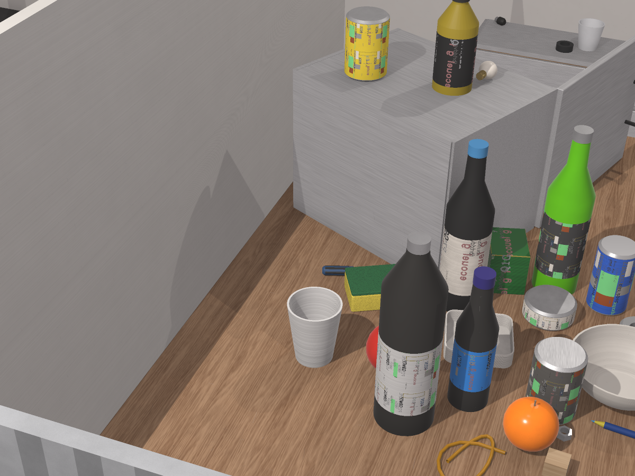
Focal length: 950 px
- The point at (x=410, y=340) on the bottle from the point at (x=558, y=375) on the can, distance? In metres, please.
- about 0.23 m
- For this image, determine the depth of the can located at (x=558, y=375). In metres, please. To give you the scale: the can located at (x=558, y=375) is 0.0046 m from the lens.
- 0.0046 m can't be right. It looks like about 1.3 m.
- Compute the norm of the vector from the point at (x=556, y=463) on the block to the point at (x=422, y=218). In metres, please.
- about 0.48 m
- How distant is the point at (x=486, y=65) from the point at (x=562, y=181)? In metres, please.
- about 0.26 m
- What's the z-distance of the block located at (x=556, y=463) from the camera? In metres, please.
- about 1.27 m
